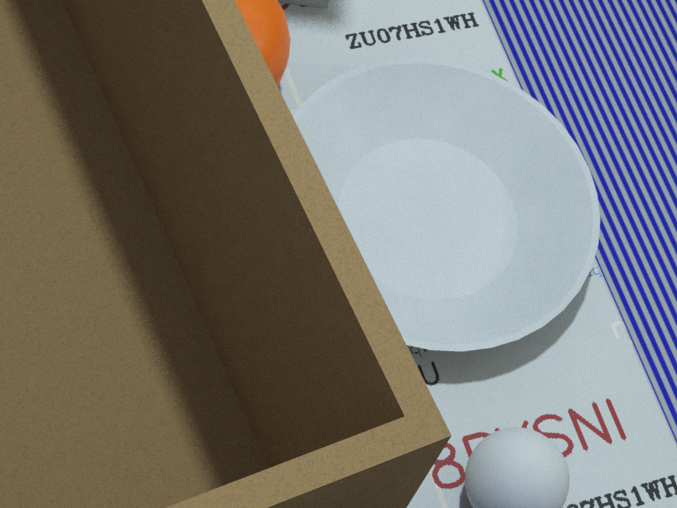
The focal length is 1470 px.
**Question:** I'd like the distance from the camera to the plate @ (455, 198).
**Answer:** Maybe 63.5 cm.

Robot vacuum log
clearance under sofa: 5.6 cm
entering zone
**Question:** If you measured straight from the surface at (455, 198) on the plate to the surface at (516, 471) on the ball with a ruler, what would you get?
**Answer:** Roughly 14 cm in a straight line.

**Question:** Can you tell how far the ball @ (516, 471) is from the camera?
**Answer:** The ball @ (516, 471) sits about 54.3 cm away.

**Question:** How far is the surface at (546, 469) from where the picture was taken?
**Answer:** Approximately 54.5 cm.

